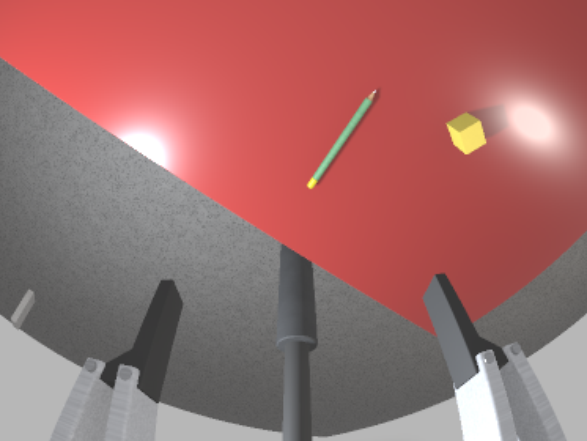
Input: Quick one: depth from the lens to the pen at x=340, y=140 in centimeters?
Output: 30 cm.
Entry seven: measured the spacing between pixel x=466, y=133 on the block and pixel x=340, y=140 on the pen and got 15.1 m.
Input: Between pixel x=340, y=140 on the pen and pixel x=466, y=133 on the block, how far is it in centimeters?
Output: 15.1 m can't be right. It looks like about 15.1 cm.
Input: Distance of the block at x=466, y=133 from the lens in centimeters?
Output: 26.4 cm.
